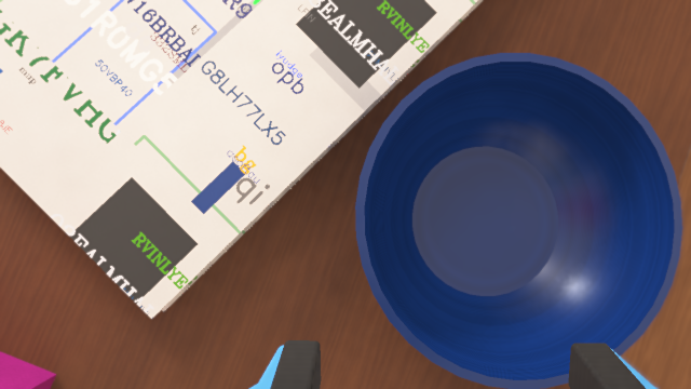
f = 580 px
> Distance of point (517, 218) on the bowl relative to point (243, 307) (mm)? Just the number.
115
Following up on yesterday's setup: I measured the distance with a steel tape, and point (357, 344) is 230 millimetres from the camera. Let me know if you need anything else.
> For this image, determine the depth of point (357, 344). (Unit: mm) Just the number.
230
